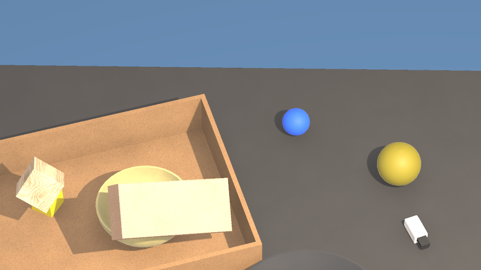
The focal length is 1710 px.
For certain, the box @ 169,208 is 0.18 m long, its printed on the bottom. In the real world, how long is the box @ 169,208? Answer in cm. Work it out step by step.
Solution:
Actual size = 18.0 cm (as stated)
No estimate is needed, so the answer is 18.0 cm.
